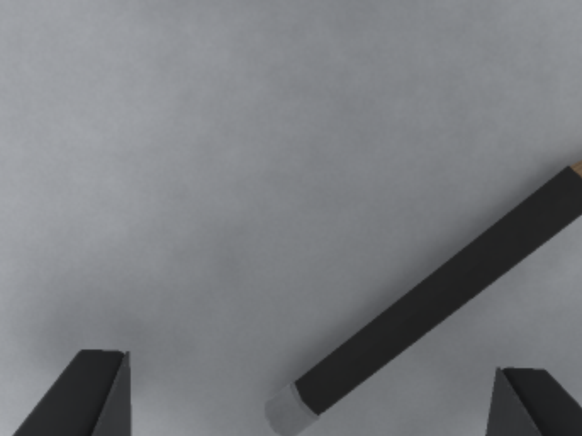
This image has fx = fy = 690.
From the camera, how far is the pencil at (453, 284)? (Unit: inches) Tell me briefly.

Approximately 4.9 inches.

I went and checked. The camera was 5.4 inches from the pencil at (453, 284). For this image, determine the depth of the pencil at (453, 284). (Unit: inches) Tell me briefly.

Depth: 5.4 inches.

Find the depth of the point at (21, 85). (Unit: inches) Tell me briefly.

That's 5.3 inches.

